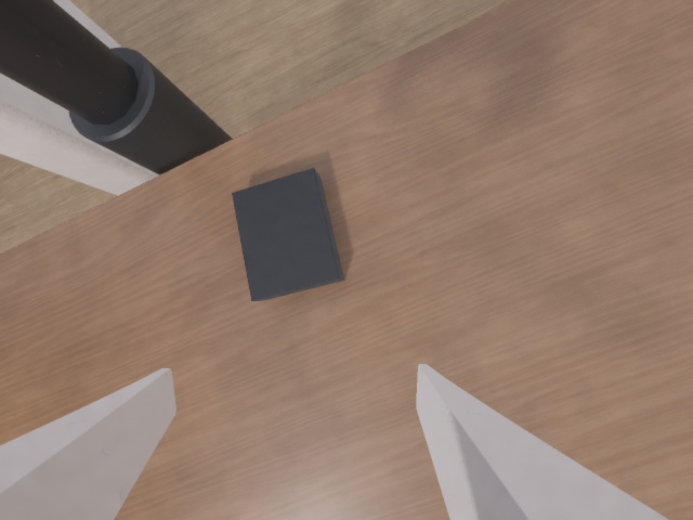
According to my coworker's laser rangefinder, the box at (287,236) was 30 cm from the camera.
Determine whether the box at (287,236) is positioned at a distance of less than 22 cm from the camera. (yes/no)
No
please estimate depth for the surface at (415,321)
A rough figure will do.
30 cm
